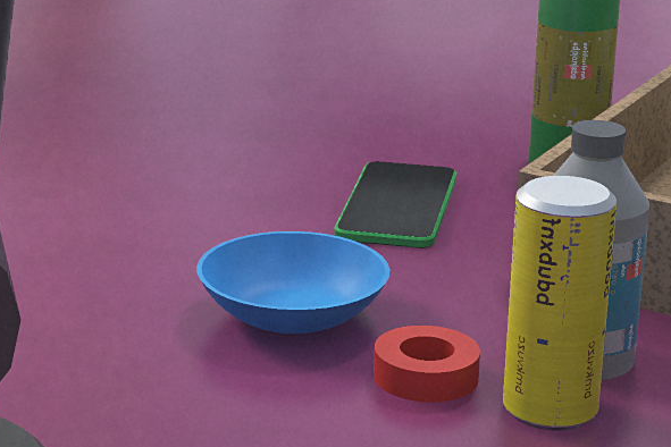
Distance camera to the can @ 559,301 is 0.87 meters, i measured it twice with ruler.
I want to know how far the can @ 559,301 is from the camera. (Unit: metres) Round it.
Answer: 0.87 meters.
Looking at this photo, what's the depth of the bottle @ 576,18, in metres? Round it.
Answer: Around 1.21 meters.
